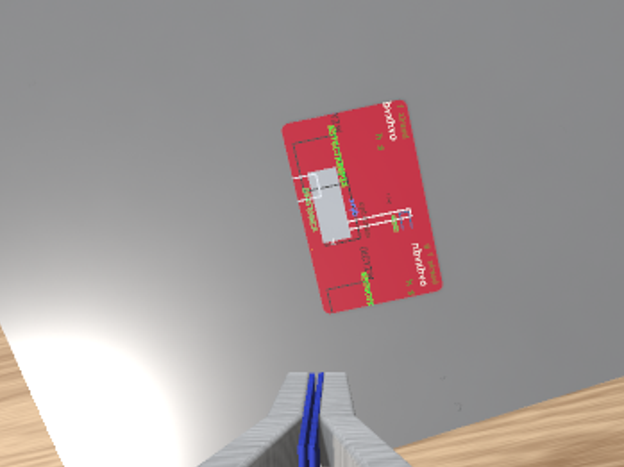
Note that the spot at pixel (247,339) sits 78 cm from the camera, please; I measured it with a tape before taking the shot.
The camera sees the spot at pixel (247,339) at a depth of 78 cm.
